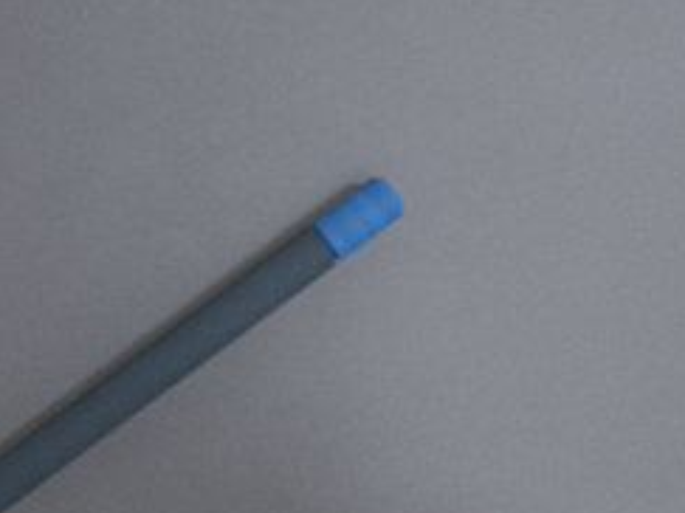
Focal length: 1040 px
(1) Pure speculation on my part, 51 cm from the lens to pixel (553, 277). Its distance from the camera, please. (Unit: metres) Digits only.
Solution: 0.159
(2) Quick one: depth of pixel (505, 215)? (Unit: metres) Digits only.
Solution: 0.158
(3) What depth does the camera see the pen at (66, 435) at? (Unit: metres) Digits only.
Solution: 0.145
